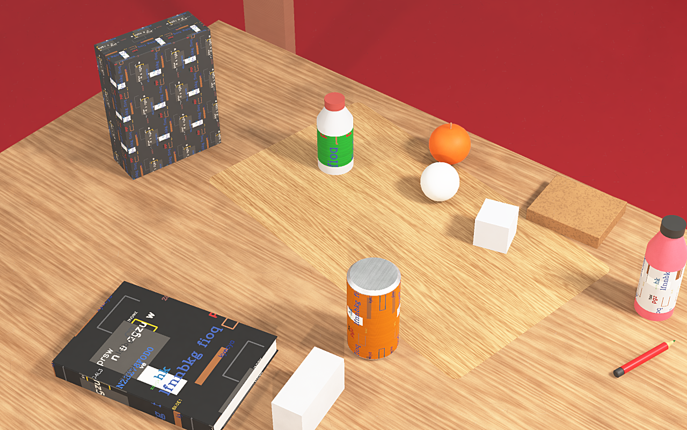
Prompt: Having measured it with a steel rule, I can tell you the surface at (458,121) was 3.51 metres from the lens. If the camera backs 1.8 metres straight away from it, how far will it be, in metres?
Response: 5.31 metres

